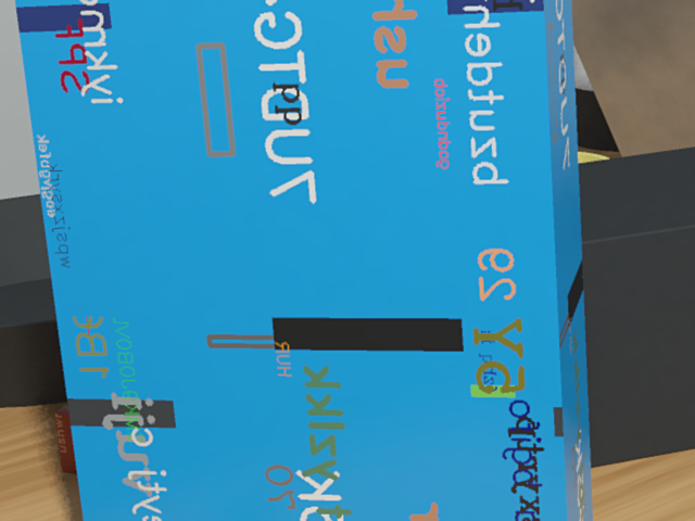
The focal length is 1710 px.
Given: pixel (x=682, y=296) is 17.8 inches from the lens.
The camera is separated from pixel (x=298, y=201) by 14.2 inches.
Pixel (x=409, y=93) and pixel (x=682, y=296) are 5.3 inches apart.
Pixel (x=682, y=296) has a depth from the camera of 17.8 inches.
